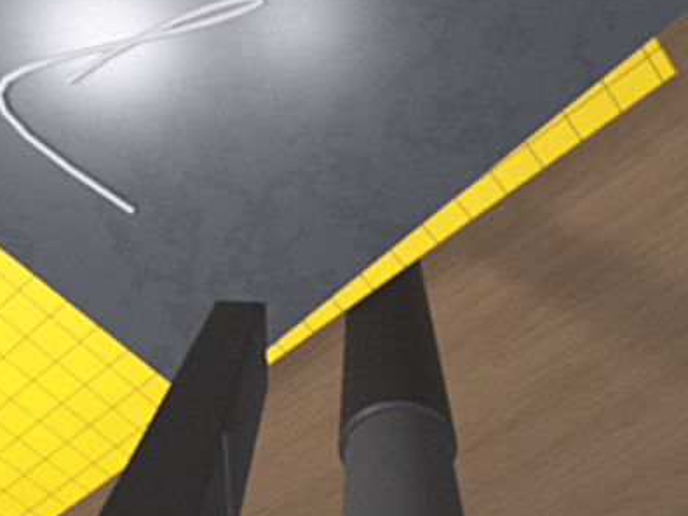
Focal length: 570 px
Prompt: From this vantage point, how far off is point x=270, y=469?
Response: 1363 millimeters.

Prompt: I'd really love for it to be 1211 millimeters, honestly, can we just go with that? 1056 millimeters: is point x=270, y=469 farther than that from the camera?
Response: Yes.

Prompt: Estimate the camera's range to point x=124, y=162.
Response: 361 millimeters.

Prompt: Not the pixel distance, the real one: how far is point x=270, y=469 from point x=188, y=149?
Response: 1156 millimeters.

